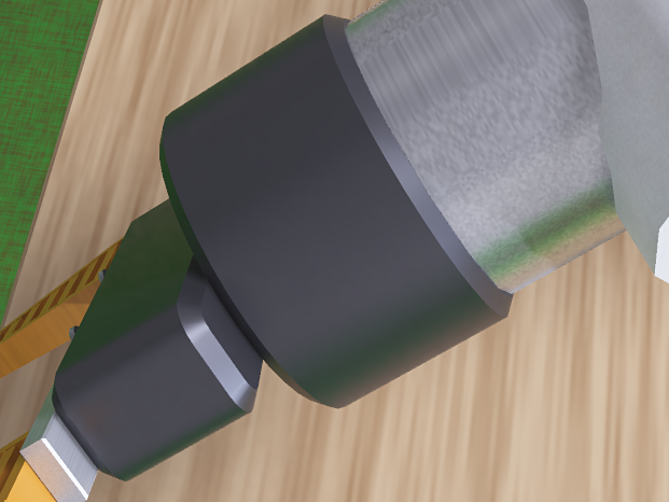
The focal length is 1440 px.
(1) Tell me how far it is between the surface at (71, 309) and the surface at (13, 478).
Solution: Somewhere around 11 cm.
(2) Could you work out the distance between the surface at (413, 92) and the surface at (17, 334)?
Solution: Roughly 14.6 cm in a straight line.
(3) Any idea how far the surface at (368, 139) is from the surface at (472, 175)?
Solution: Just about 2 cm.
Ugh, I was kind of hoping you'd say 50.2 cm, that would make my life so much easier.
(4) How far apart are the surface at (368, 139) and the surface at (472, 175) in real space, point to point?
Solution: 2 cm
